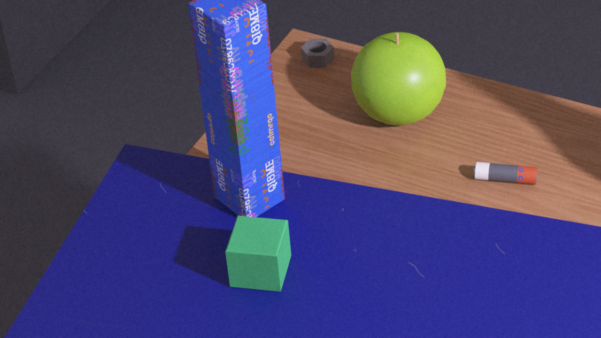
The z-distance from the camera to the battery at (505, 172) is 1.3m.
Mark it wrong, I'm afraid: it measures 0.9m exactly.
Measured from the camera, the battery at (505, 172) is 0.9m away.
